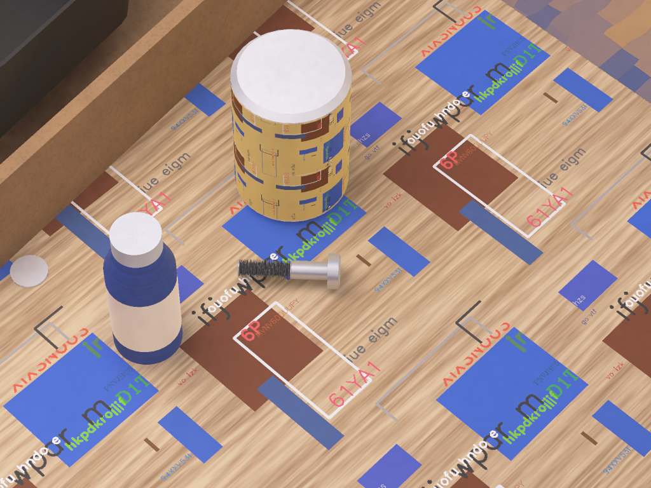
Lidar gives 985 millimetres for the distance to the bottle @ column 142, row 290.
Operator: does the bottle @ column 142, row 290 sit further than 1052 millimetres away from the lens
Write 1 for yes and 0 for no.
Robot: 0
